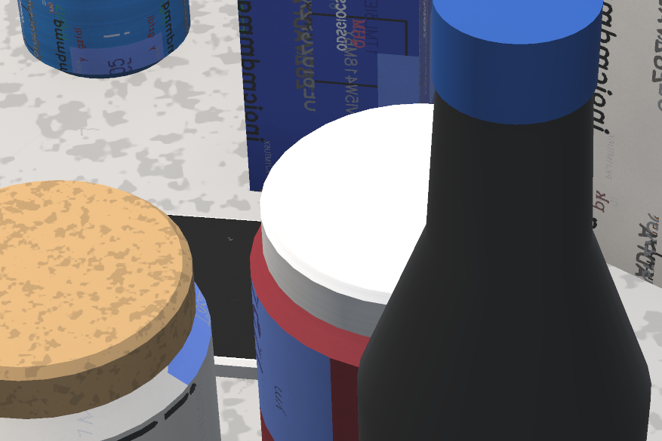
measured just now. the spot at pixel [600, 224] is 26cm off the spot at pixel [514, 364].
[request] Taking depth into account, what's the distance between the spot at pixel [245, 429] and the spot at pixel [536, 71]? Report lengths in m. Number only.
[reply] 0.264
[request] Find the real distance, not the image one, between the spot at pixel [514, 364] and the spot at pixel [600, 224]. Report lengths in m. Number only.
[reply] 0.26
